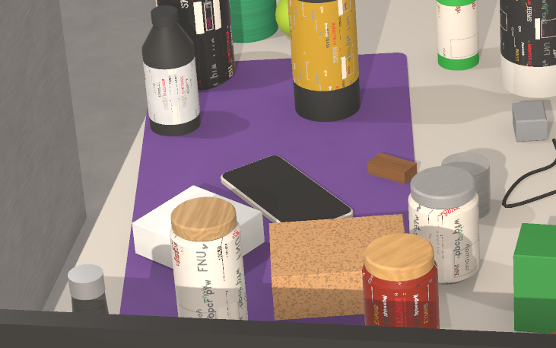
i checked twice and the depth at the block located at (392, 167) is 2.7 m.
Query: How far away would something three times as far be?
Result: 8.1 m
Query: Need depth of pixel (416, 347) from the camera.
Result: 1.82 m
